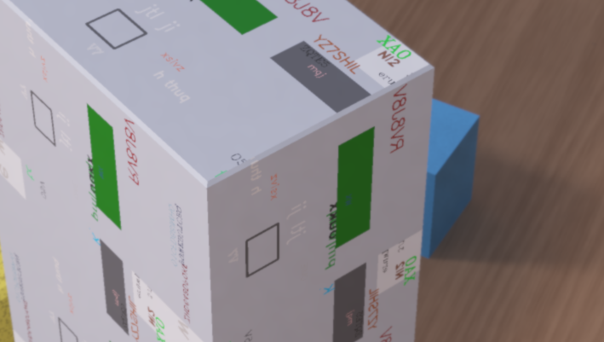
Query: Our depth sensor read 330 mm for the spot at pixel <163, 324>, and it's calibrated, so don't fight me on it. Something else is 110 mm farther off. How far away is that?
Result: Going by the figure you gave, it's 440 mm.
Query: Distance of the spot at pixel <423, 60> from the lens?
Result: It's 313 mm away.
